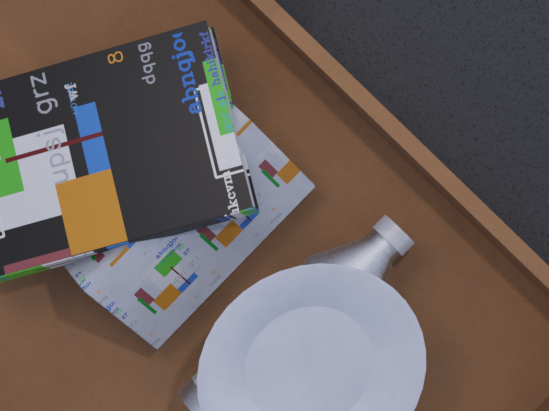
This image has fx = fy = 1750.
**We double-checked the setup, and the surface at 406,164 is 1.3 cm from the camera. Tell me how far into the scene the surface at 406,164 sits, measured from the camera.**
It looks closer to 1.31 m, so I'd double-check that 1.3 cm.

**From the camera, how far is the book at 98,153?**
Around 1.23 m.

